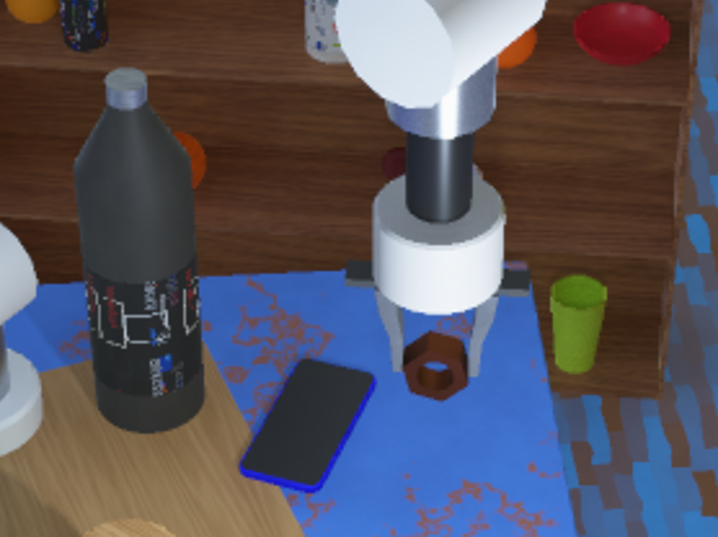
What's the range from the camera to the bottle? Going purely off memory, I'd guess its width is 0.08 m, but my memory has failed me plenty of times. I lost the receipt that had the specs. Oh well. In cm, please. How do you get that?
Physical span: about 8.4 cm
Edge pixels: (84, 255), (195, 245)
Apparent span = sqrt((195 - 84)^2 + (255 - 245)^2) = 111 px
Focal length: about 2600 px
Depth = focal length * physical span / apparent span = 2600 * 8.4 / 111 = 196.8 cm
